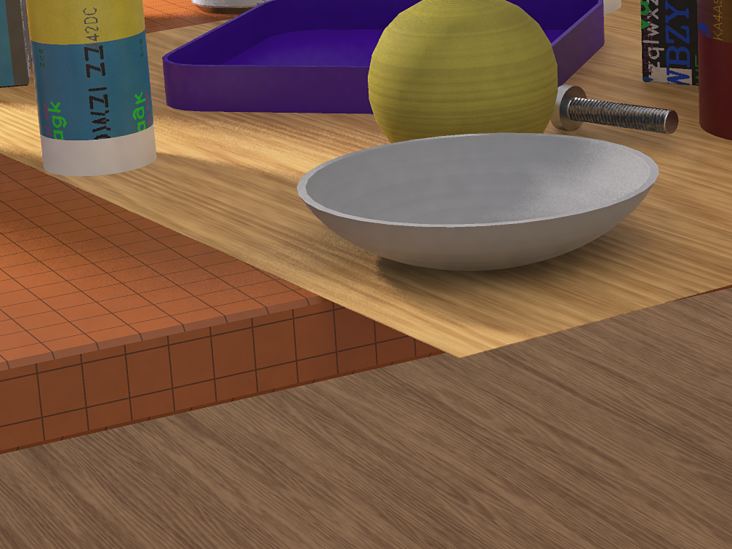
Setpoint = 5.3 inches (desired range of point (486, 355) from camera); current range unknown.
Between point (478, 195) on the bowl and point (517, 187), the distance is 0.6 inches.
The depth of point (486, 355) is 130.4 inches.
